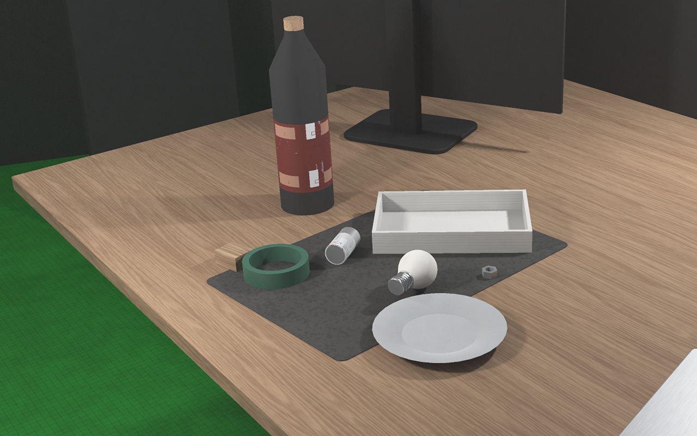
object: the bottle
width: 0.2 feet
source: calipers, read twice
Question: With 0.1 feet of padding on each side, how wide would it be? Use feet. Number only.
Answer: 0.4

